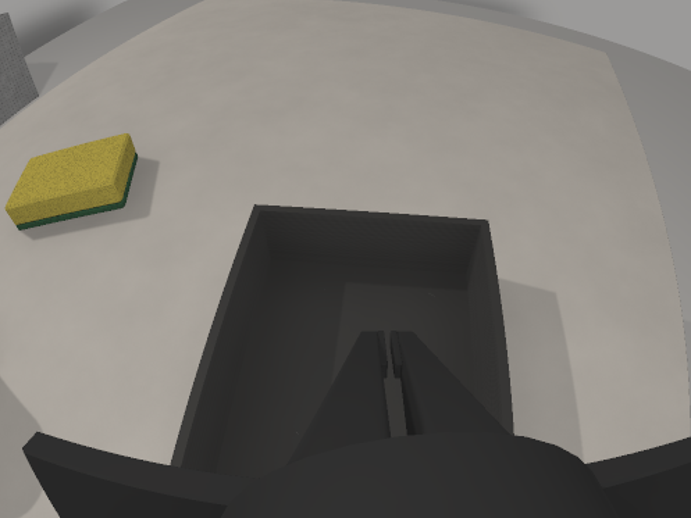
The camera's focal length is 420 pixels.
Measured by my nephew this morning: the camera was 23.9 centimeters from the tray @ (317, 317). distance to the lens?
23.9 centimeters.
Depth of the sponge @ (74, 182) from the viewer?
~28.6 centimeters.
